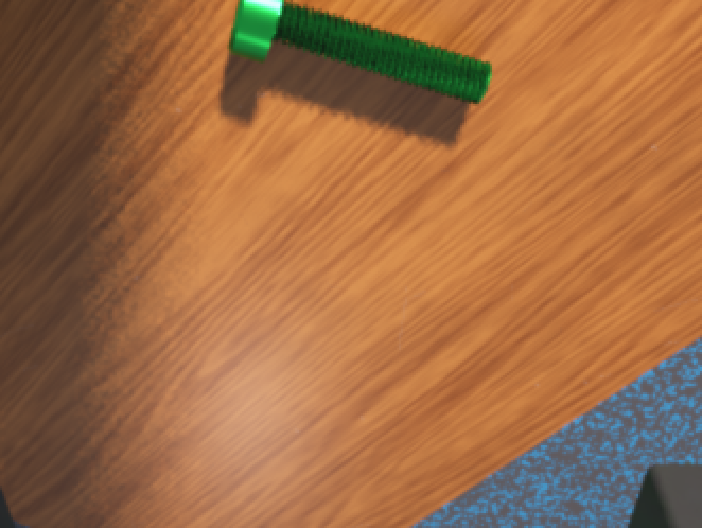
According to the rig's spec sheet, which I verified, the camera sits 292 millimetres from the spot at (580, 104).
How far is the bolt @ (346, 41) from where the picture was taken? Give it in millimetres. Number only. 260
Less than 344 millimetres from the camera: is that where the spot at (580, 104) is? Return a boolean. True
